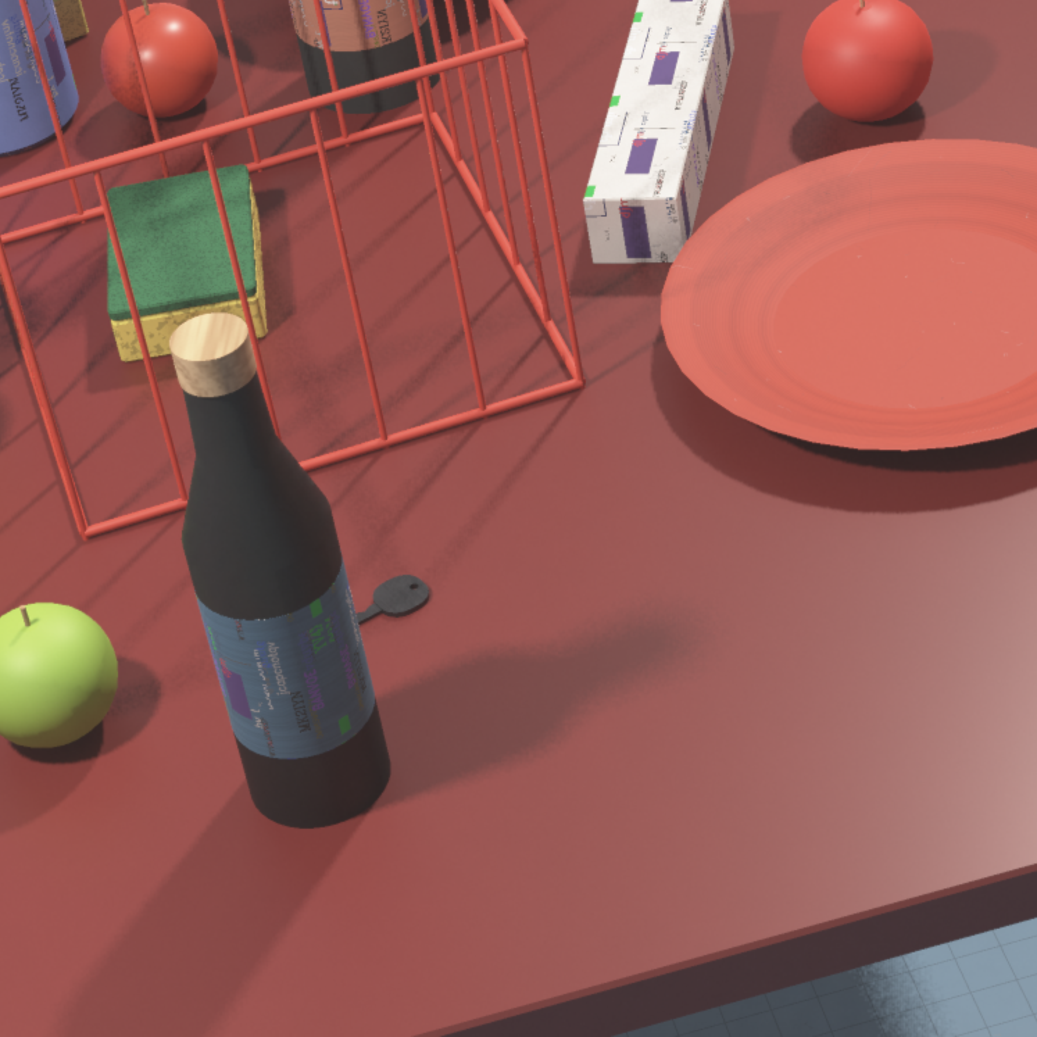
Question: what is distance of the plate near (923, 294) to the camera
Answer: Roughly 1.57 m.

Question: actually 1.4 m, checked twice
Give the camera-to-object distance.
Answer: 1.4 m.

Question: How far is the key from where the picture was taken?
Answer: Roughly 1.3 m.

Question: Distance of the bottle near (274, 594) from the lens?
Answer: Roughly 1.14 m.

